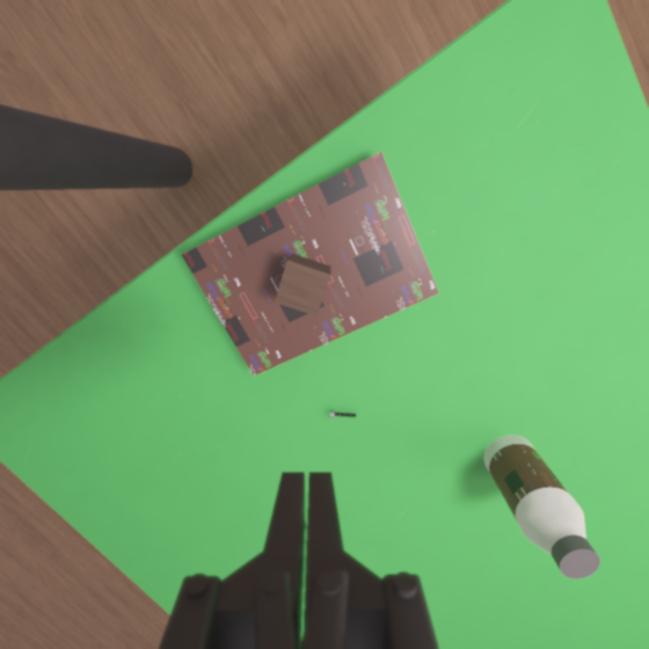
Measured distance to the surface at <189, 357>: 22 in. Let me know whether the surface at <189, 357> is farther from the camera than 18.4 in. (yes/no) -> Yes
